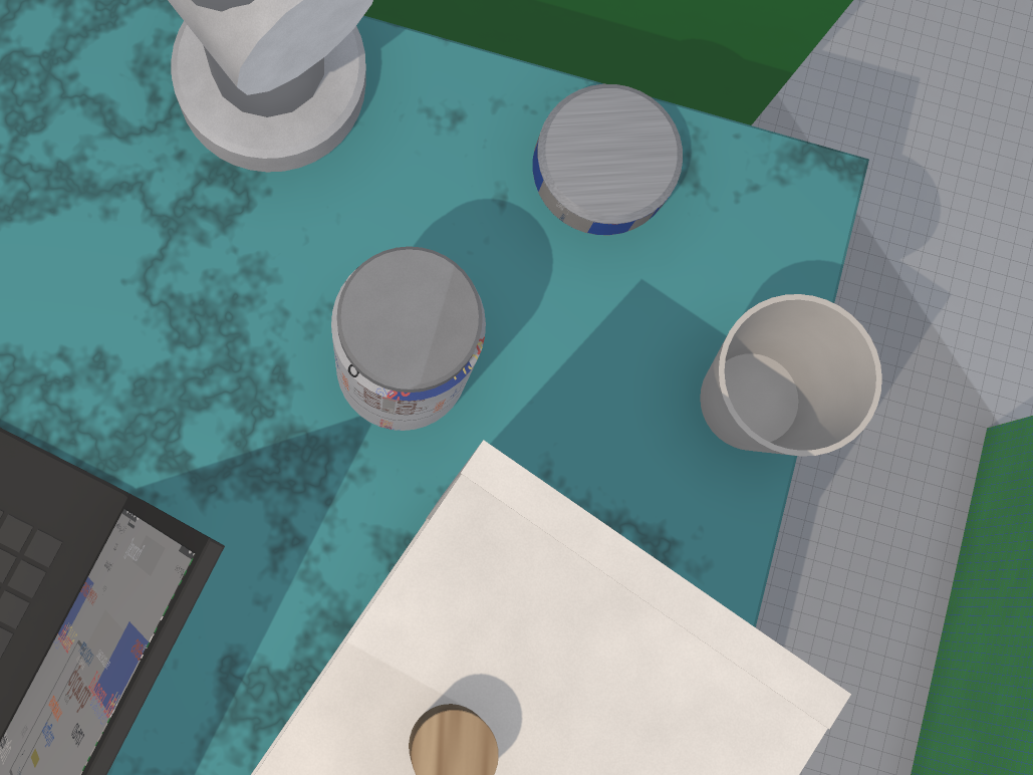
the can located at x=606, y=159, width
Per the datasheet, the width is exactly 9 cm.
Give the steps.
True size = 9.0 cm (your figure)
No estimate is needed, so the answer is 9.0 cm.
